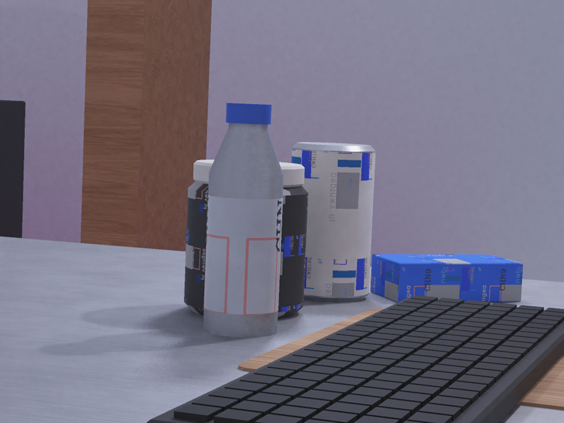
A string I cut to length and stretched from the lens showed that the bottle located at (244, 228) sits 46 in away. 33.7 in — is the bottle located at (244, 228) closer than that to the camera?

No

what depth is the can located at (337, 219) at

54.7 in

